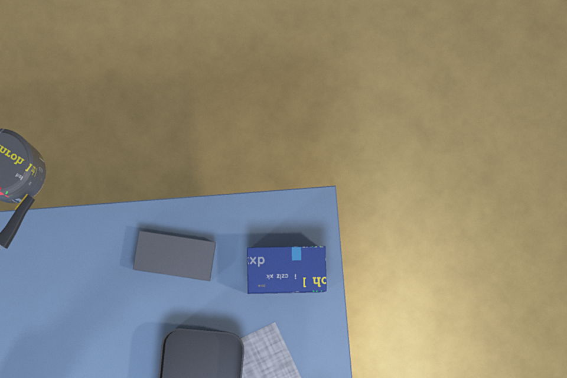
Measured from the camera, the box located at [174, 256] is 1.8 m away.
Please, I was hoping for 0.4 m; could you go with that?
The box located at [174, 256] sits 1.8 m from the camera.
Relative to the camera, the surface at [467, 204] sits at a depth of 2.6 m.
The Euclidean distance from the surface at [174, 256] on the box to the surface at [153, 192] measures 0.8 m.
